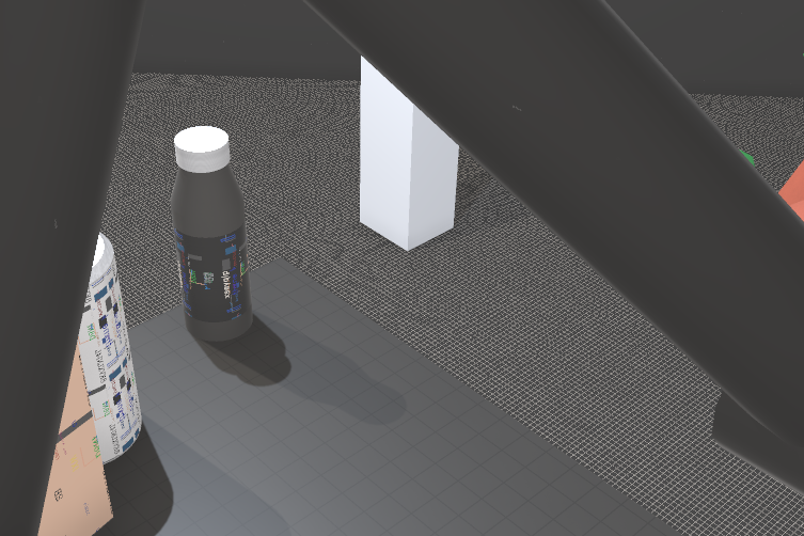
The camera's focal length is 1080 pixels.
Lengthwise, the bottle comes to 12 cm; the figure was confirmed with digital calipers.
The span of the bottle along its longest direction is 12 cm.
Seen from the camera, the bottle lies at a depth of 55.9 cm.
